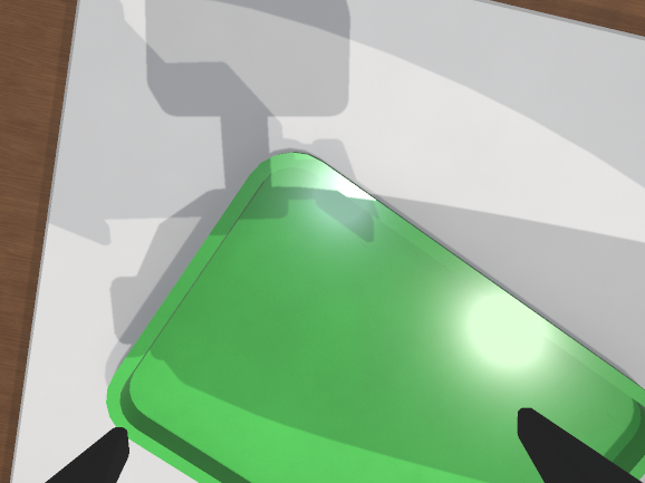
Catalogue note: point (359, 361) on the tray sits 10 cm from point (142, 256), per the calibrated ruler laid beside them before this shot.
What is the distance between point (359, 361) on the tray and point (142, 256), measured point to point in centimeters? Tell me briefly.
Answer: Straight line: 10 cm.
